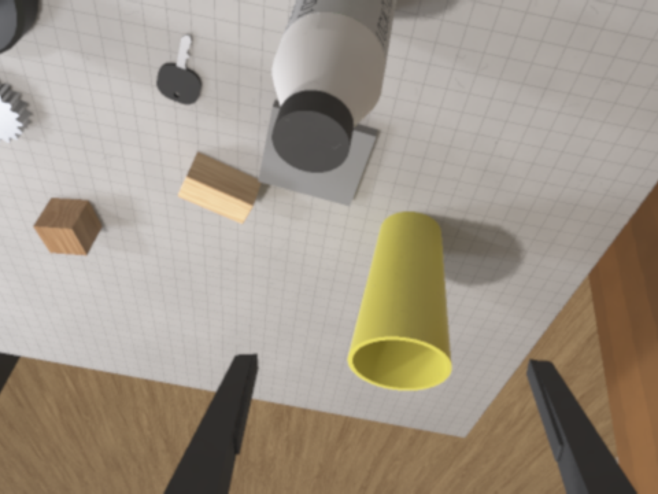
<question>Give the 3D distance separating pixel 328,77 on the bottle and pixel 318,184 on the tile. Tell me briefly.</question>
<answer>Roughly 7.6 inches in a straight line.</answer>
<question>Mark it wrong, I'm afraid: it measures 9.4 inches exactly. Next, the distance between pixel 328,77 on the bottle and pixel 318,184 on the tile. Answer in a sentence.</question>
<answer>It comes to 9.4 inches.</answer>
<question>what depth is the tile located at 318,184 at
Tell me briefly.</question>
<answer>20.6 inches from the camera.</answer>
